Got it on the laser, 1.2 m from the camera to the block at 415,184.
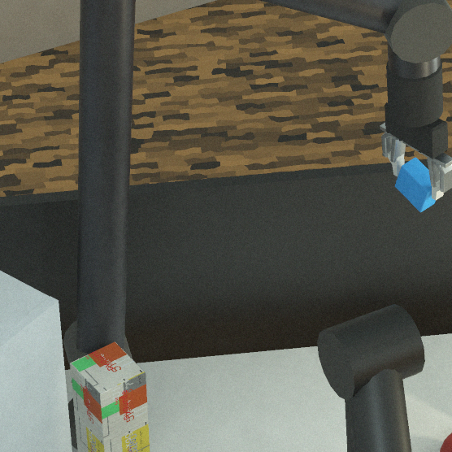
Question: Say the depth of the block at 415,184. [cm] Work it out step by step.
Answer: Distance from the camera ≈ 120.0 cm (as stated)
There's nothing to calculate: the depth is 120.0 cm.
